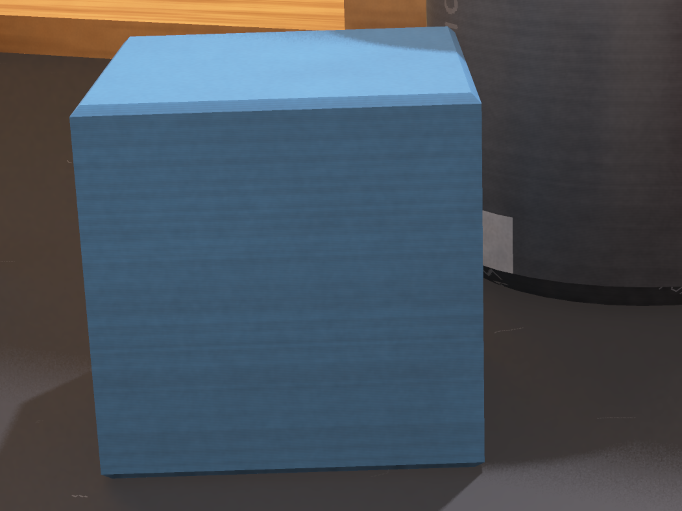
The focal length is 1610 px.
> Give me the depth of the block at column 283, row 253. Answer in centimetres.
23.9 centimetres.
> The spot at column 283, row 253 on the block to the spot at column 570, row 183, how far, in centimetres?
8.8 centimetres.
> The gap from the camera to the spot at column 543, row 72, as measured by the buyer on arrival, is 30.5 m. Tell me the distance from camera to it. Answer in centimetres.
About 30.5 centimetres, going by the photo. Is 30.5 m a typo?
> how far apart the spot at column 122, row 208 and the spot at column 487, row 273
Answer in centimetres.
11.4 centimetres.
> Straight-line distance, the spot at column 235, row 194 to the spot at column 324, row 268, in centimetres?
1.7 centimetres.
